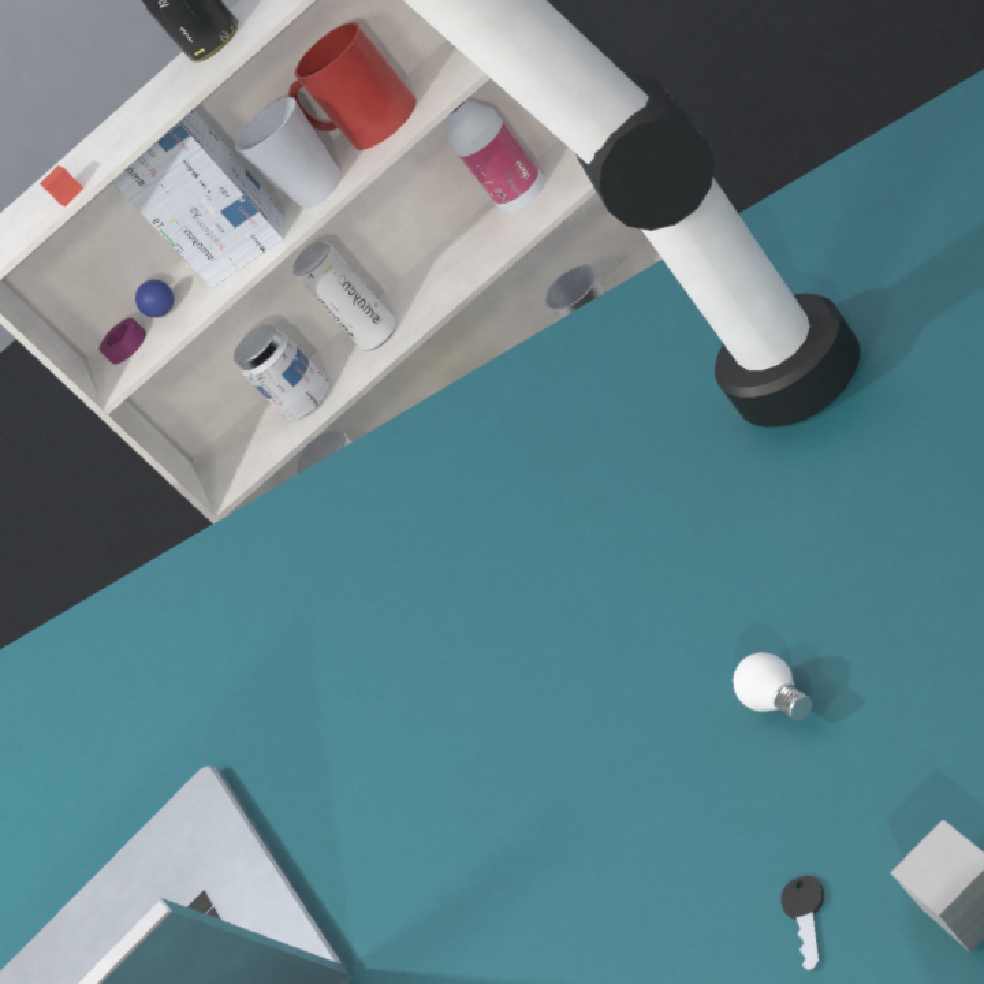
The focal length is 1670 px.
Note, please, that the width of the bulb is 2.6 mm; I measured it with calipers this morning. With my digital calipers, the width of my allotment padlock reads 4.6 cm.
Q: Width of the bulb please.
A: Roughly 2.6 cm. The 2.6 mm figure must have the wrong number or unit.
